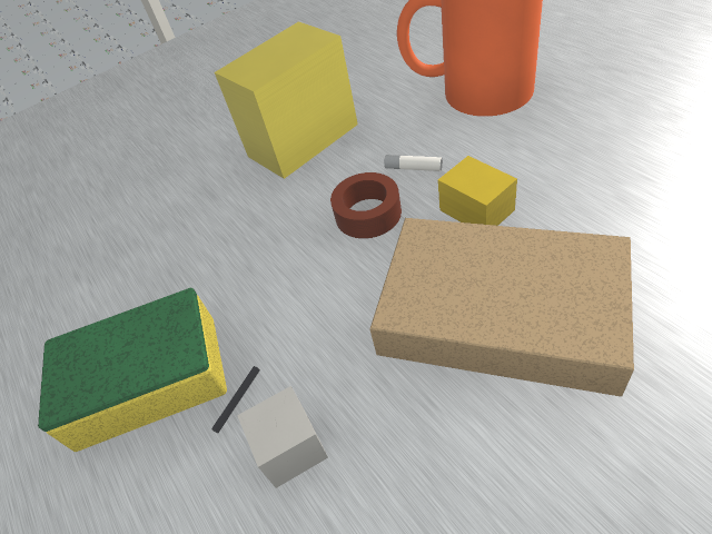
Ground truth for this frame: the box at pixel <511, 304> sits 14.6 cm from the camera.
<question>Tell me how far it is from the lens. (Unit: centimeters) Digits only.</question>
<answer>14.6</answer>
